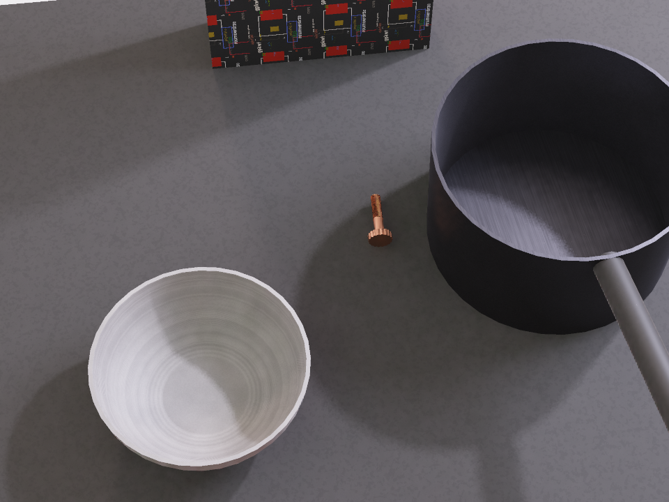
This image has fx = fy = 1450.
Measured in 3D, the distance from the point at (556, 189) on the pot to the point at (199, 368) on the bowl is 12.8 in.
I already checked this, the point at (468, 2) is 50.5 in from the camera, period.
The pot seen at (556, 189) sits 46.2 in from the camera.
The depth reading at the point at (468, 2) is 50.5 in.
